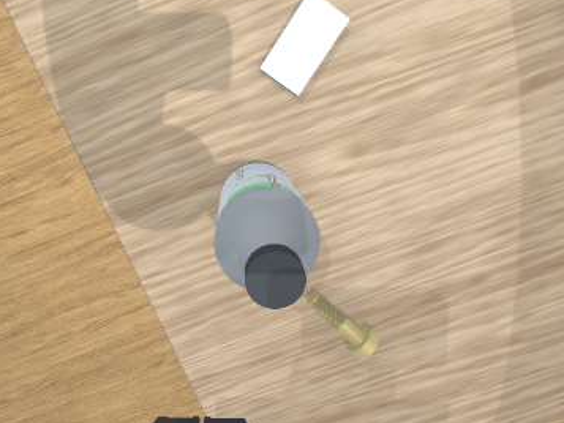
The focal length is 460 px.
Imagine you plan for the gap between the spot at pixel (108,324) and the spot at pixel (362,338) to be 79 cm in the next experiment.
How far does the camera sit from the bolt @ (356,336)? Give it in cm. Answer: 43.3
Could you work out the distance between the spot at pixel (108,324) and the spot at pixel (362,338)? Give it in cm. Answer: 99.7
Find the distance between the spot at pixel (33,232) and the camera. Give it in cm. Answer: 115.8
